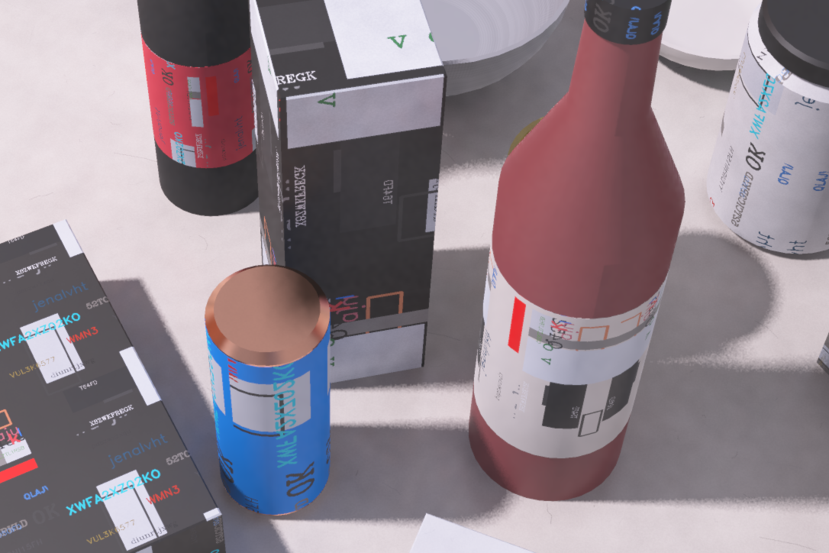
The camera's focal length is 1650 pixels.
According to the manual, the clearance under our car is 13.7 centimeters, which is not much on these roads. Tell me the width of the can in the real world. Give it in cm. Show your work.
Distance ≈ 72.1 cm
Opposite edges: (211, 389), (329, 389)
Apparent size = 329 − 211 = 118 px
True size = distance × apparent size / focal length = 72.1 × 118 / 1650 = 5.2 cm
